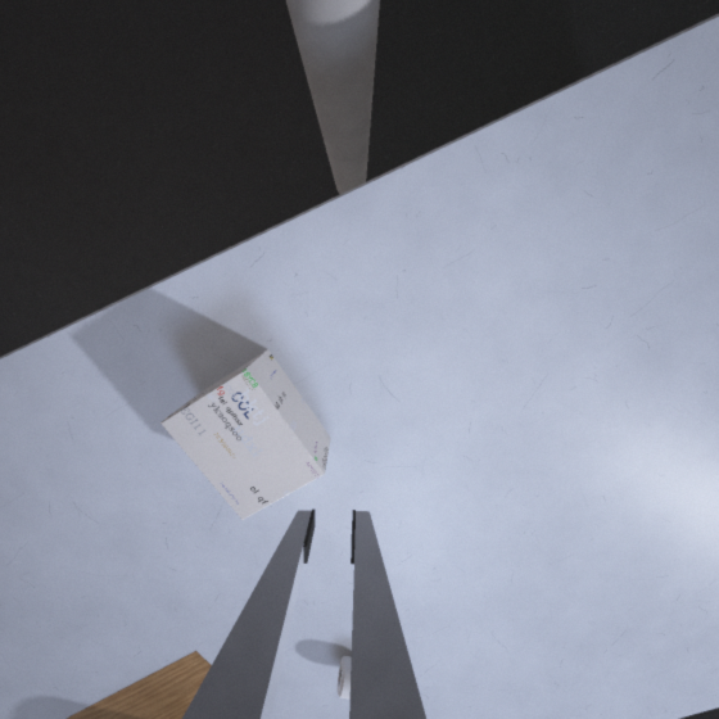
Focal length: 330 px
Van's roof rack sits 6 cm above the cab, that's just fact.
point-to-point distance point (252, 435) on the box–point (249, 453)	1.4 cm
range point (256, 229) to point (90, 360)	87.7 cm
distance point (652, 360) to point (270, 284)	31 cm
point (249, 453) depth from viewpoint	22.9 cm
